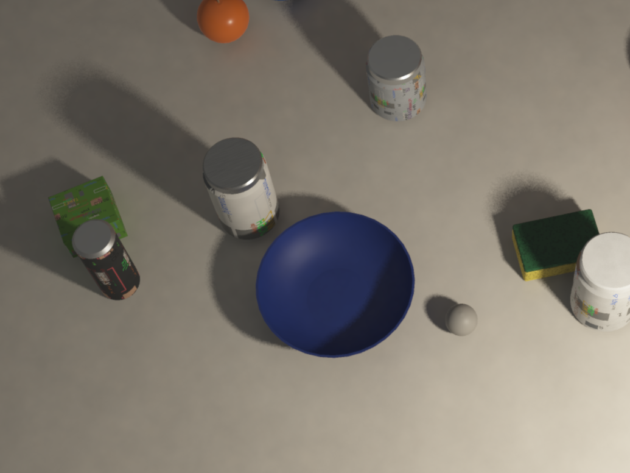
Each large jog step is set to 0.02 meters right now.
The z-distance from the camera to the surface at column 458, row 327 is 1.48 meters.
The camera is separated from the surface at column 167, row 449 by 1.49 meters.
